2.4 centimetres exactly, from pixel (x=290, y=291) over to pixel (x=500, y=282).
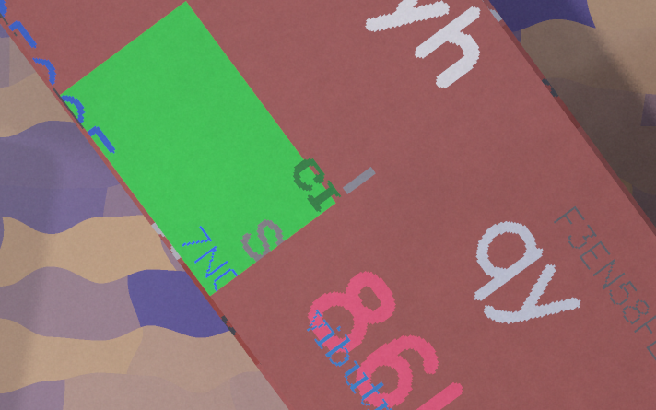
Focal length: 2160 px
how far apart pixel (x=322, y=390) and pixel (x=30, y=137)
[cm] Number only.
7.7
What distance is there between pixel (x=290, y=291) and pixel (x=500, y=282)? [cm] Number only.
2.4
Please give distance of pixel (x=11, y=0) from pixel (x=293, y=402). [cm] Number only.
5.6
